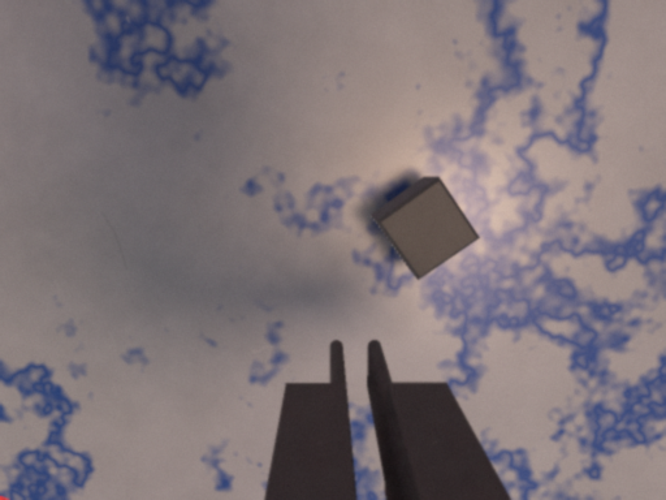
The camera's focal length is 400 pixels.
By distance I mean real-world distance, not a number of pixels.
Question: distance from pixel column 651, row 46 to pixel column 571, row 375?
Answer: 16cm

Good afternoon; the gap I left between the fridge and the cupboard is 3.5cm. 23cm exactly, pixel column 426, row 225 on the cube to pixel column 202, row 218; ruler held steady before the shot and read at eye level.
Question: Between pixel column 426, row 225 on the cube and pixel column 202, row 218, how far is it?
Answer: 23cm

